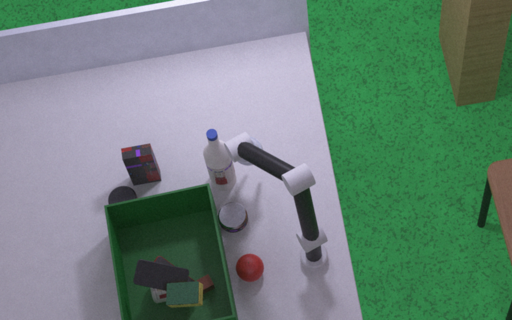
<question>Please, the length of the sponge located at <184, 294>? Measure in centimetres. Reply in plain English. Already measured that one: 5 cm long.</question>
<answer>5 cm end to end.</answer>
